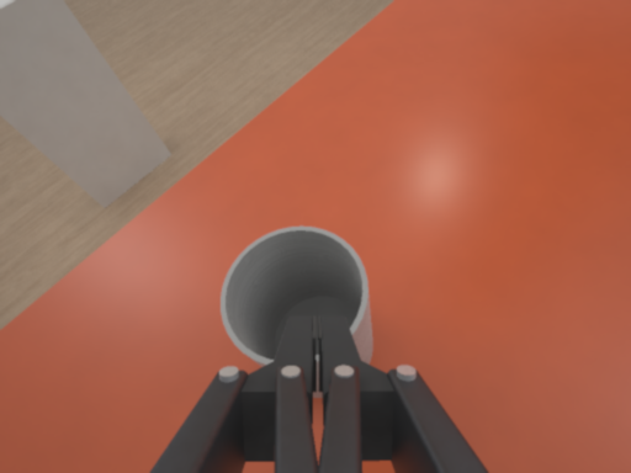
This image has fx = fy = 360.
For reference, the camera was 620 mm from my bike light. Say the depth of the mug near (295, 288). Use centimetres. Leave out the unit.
28.9

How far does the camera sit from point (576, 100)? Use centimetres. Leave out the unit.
38.7

